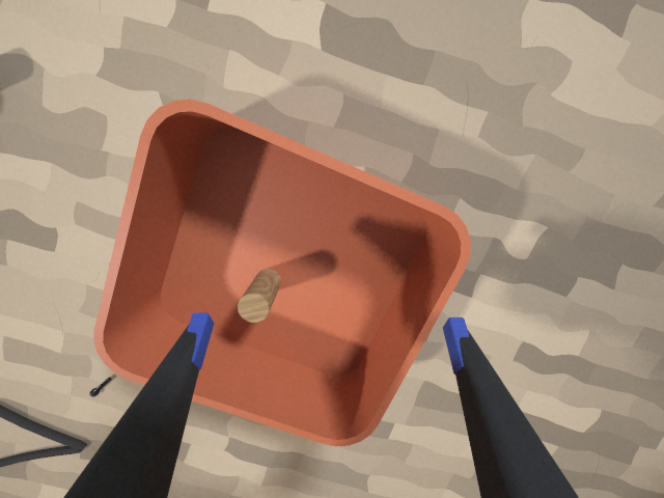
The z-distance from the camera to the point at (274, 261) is 8 in.
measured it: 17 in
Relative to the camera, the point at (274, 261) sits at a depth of 17 in.
